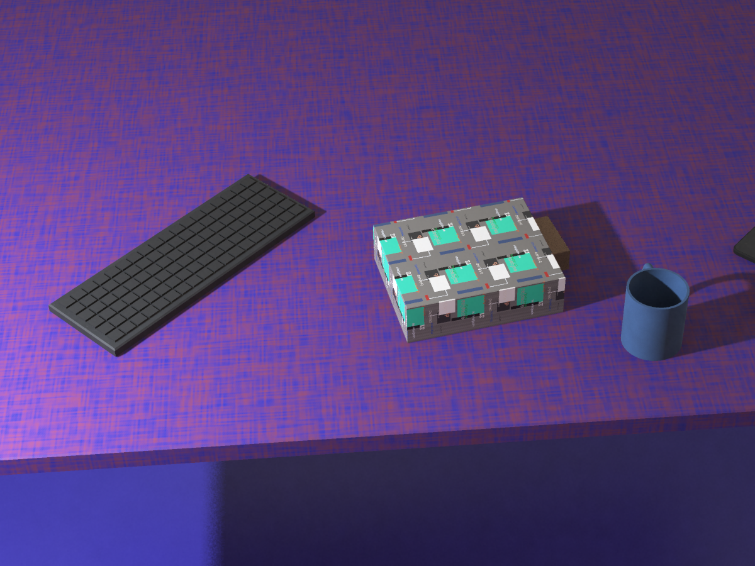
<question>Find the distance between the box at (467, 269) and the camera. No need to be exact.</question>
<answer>1.9 m.</answer>
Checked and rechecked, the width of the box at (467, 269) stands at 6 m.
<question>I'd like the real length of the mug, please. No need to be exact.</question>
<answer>I'd say 0.1 m.</answer>
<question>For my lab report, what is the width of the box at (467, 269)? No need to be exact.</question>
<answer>About 0.2 m, going by the photo. Is 6 m a typo?</answer>
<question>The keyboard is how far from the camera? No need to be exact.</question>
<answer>Somewhere near 2 m.</answer>
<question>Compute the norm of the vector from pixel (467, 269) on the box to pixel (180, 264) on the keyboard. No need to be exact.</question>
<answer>0.4 m or so.</answer>
